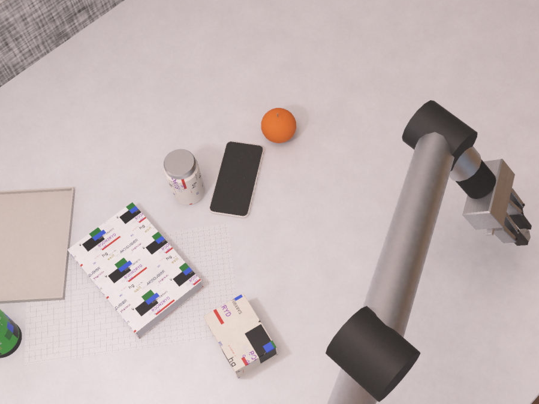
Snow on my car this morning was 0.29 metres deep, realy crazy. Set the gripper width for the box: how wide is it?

0.08 metres

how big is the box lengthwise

0.12 metres

